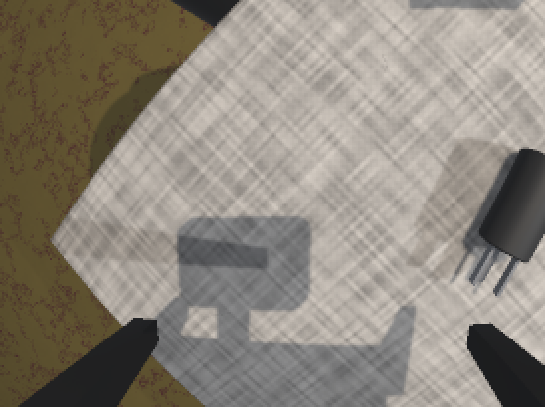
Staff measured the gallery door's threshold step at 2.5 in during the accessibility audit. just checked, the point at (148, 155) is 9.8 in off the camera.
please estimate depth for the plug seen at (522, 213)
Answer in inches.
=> Depth: 6.8 in.
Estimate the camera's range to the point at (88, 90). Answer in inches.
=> The depth is 56.9 in.
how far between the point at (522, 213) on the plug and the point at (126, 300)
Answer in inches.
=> It comes to 9.4 in.
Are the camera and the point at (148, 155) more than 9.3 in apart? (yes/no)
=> yes
